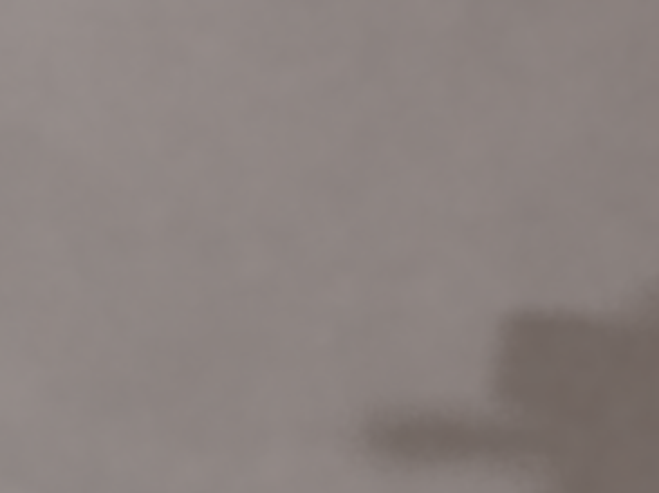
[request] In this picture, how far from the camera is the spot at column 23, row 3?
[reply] 13.5 cm
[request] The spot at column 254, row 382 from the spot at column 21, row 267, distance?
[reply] 4 cm
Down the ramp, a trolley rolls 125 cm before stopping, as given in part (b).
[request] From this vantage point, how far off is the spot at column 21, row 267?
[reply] 16 cm
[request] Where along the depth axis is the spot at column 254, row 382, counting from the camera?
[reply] 17.4 cm
